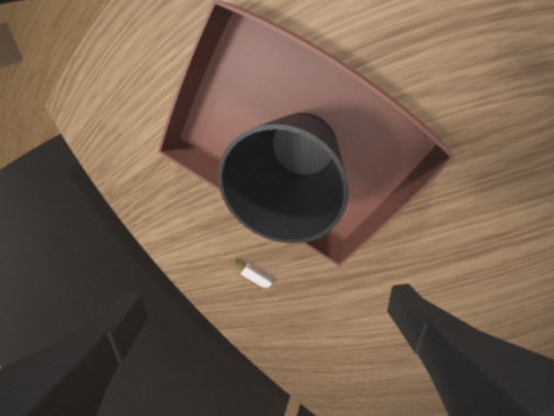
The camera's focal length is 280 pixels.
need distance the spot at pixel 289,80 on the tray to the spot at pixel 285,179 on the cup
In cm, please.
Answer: ~8.8 cm
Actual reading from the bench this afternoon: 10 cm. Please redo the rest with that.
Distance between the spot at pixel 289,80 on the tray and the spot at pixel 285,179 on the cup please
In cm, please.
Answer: I'll go with the given 10 cm.
